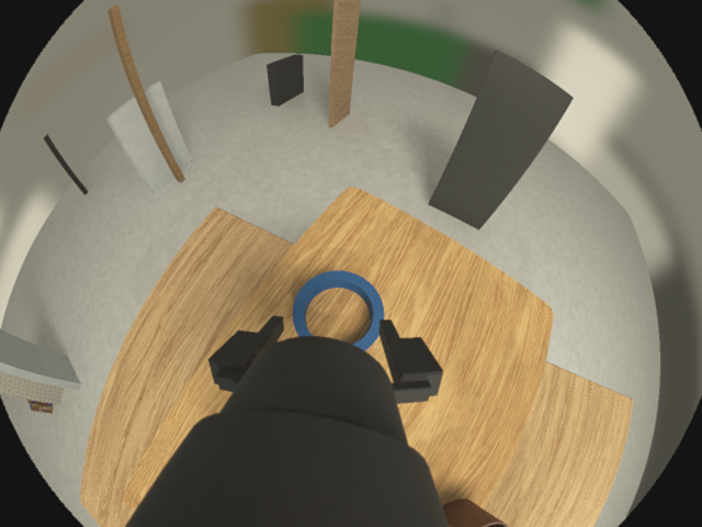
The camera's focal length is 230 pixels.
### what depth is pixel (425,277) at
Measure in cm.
The z-distance from the camera to pixel (425,277) is 30.3 cm.

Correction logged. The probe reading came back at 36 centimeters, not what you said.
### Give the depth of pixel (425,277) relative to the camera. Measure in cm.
In camera coordinates, pixel (425,277) has a depth of 36 cm.

